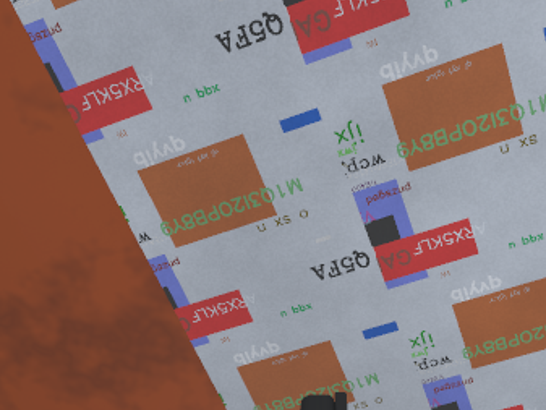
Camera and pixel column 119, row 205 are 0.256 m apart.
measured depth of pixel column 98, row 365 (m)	0.288
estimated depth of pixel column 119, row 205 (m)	0.256
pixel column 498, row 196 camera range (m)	0.242
